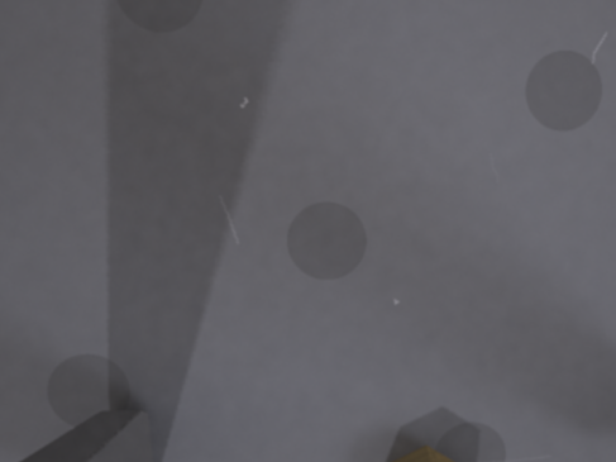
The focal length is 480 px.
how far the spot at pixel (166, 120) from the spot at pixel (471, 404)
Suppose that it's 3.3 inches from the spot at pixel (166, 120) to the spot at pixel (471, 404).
3.3 inches
